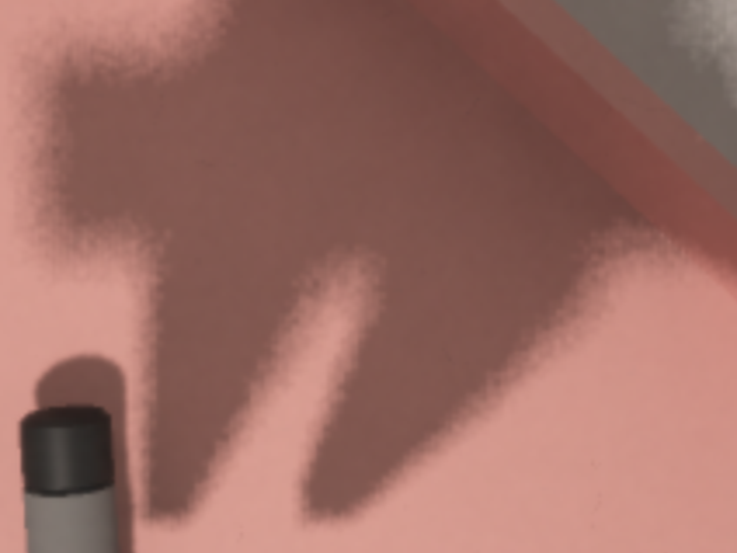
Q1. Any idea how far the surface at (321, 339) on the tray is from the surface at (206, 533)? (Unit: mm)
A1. 33mm

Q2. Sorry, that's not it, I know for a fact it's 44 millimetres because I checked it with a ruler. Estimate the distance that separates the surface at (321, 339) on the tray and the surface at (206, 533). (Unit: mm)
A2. 44mm

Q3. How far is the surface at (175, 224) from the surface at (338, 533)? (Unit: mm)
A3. 68mm

